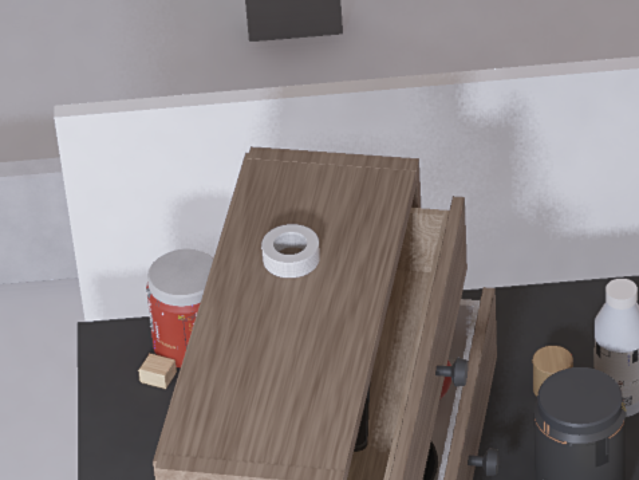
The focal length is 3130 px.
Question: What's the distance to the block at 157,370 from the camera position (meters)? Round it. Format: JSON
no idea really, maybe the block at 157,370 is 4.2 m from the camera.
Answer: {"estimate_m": 3.2}

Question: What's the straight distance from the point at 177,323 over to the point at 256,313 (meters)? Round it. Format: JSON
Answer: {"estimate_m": 0.3}

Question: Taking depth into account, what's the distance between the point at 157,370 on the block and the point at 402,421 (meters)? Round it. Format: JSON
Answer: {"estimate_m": 0.4}

